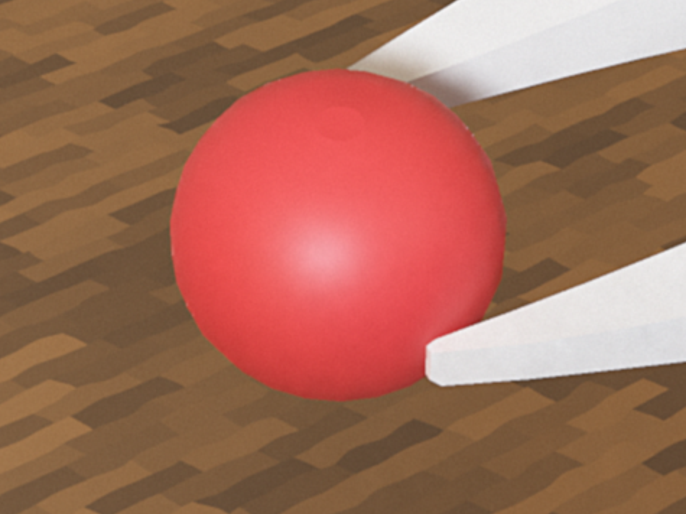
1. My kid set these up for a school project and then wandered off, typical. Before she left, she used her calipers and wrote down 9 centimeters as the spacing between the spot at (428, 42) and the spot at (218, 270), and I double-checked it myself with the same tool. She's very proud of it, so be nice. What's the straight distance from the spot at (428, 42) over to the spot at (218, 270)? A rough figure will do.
9 centimeters
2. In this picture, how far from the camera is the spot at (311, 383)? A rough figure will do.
approximately 64 centimeters
